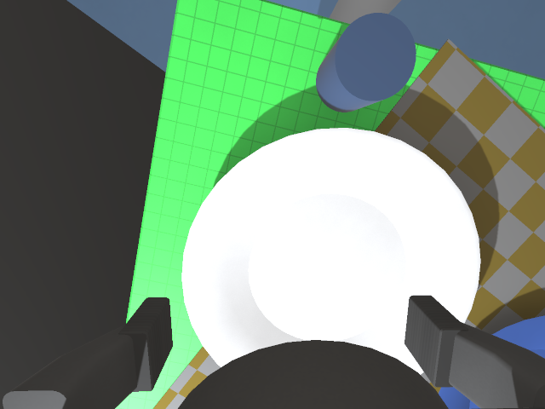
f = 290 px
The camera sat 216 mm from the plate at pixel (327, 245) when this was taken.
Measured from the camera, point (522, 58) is 1059 mm away.
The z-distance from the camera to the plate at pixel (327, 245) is 216 mm.
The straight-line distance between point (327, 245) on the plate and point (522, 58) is 1327 mm.
